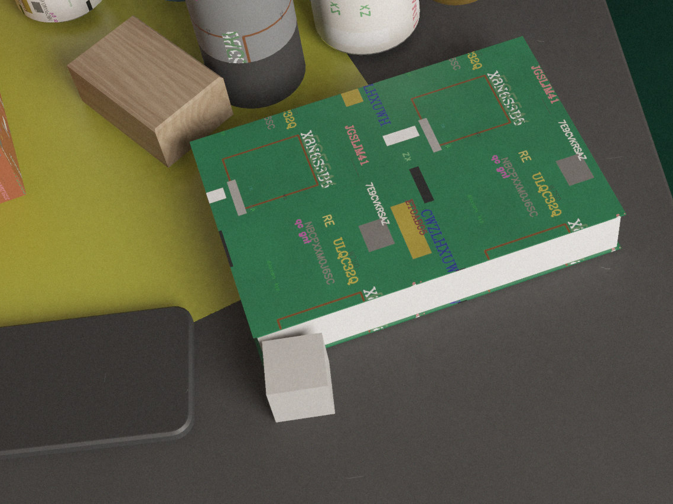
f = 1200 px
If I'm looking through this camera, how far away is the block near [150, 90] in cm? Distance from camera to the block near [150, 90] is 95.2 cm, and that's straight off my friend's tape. 95.2 cm
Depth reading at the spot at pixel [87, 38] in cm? 106.1 cm
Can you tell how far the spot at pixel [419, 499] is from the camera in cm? 78.6 cm
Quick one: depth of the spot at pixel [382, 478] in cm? 79.8 cm
